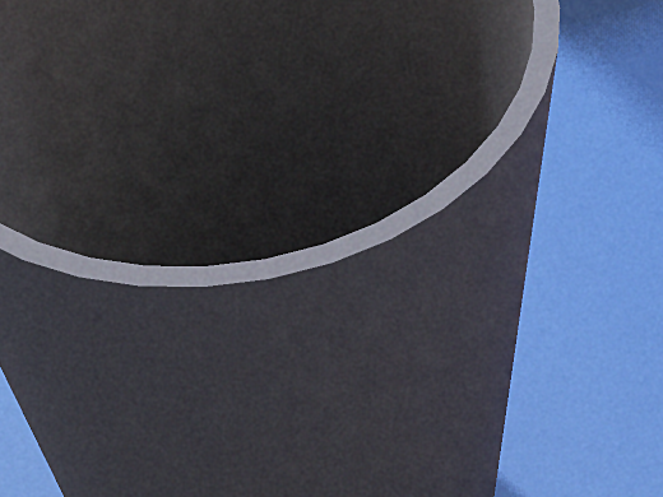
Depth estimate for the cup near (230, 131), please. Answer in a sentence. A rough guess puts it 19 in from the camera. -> The z-distance from the camera to the cup near (230, 131) is 14.9 in.
